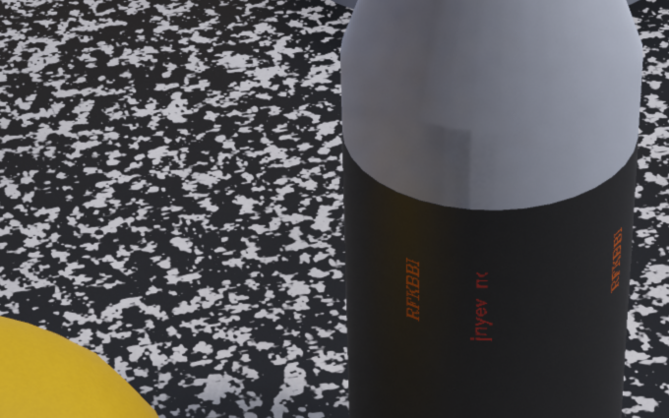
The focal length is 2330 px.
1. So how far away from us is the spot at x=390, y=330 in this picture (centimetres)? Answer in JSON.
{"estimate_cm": 37.5}
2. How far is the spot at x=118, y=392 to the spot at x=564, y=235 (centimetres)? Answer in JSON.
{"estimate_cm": 7.3}
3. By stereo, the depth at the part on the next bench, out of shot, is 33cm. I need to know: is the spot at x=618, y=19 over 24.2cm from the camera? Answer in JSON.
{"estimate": true}
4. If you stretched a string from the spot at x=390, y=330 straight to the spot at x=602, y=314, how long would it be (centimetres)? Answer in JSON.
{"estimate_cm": 3.4}
